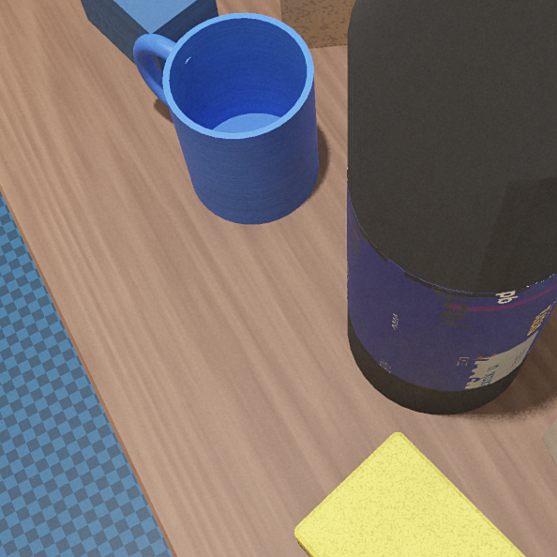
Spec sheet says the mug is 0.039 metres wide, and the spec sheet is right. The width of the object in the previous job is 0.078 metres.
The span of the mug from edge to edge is 0.039 metres.
